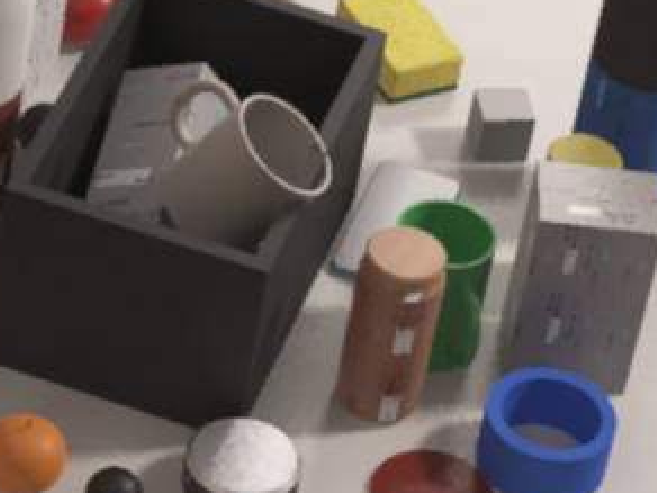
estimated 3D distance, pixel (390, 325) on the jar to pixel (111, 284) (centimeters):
21
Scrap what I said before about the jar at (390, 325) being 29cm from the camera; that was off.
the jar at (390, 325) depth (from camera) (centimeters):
362
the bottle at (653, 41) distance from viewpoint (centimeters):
375
